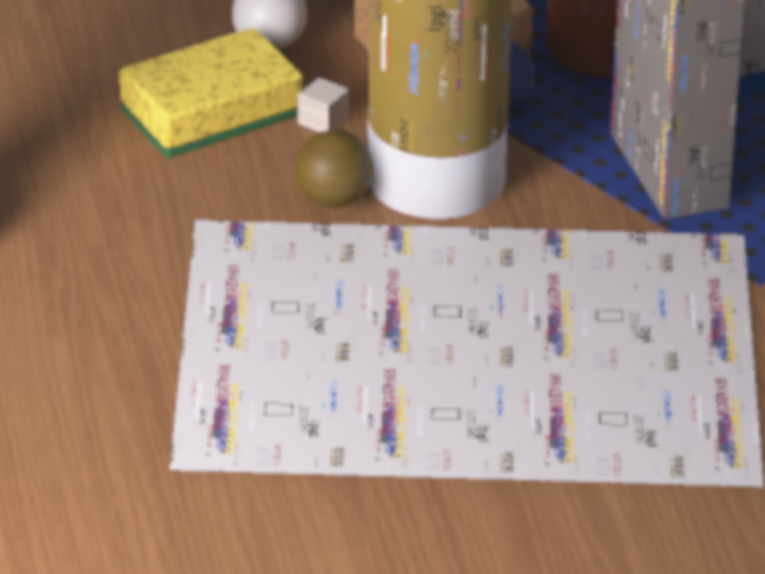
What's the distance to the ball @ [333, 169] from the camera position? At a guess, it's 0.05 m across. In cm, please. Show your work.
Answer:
Physical size ≈ 4.1 cm
Opposite edges: (296, 168), (372, 168)
Size in pixels = 372 - 296 = 76 px
Focal length ≈ 4260 px
Distance from the camera = focal length × physical size / size in pixels = 4260 × 4.1 / 76 = 229.8 cm
